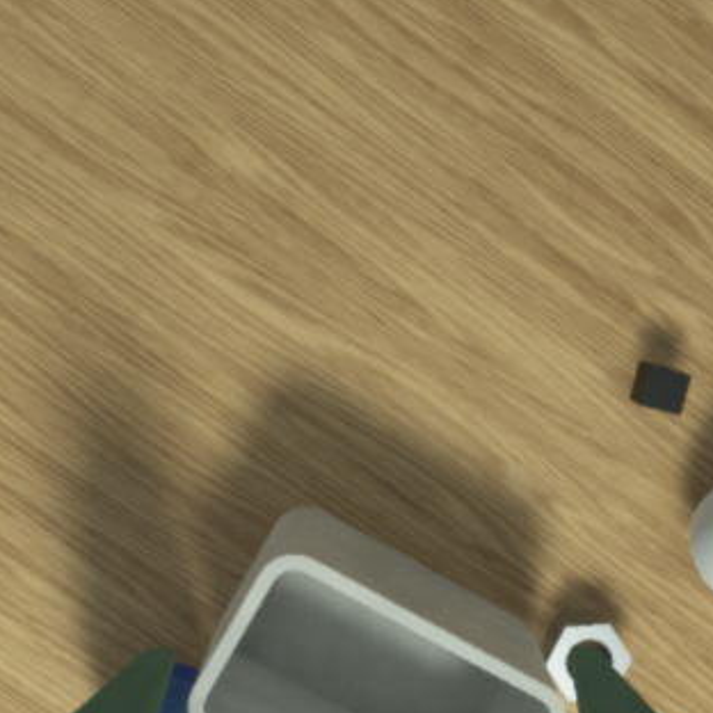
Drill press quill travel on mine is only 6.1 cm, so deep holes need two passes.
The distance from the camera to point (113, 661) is 48.4 cm.
